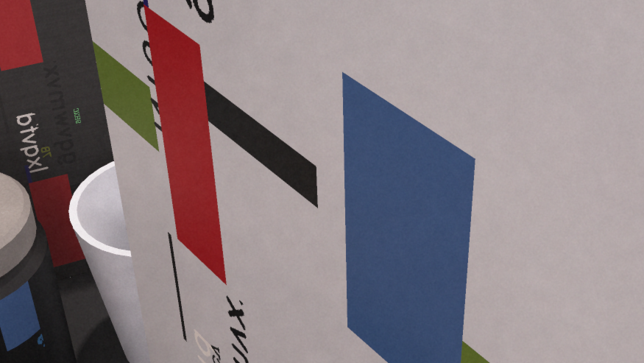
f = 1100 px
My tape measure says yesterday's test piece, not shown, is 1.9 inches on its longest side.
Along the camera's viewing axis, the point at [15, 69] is 17.6 inches out.
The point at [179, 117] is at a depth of 11.3 inches.
